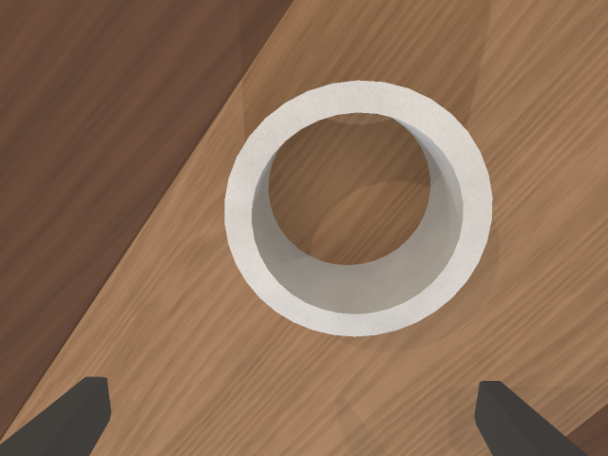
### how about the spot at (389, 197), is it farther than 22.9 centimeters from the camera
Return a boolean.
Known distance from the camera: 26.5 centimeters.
true

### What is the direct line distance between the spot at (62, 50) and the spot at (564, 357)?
Straight line: 38.9 centimeters.

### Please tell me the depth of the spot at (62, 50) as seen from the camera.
That's 24.9 centimeters.

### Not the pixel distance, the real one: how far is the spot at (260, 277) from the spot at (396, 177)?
It comes to 10.9 centimeters.

